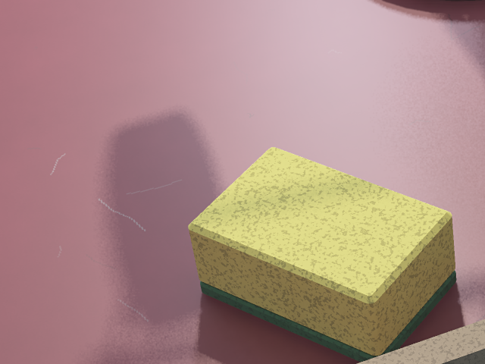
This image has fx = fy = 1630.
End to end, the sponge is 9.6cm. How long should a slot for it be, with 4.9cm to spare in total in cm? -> 14.5cm.
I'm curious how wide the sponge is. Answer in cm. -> 6.5cm.
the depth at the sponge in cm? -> 61.2cm.
